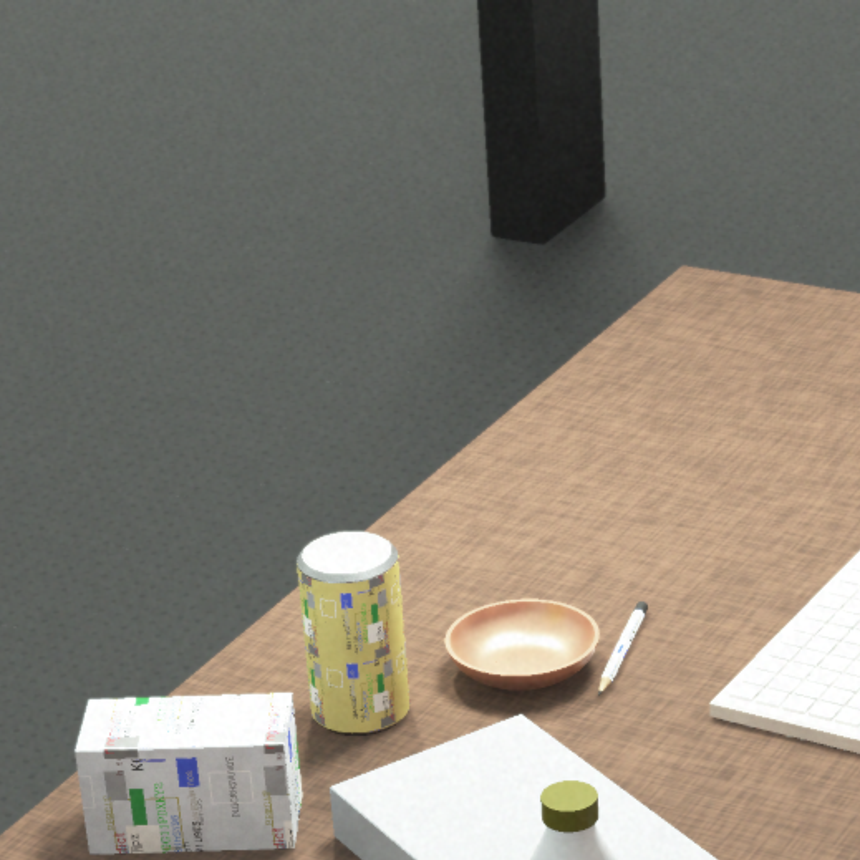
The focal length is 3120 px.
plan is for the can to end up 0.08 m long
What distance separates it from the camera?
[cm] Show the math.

True size ≈ 13.4 cm
Endpoints: (345, 532), (361, 735)
Size in pixels = √((361 - 345)² + (735 - 532)²) = 204 px
Depth = focal length · true size / size in pixels = 3120 · 13.4 / 204 = 204.9 cm
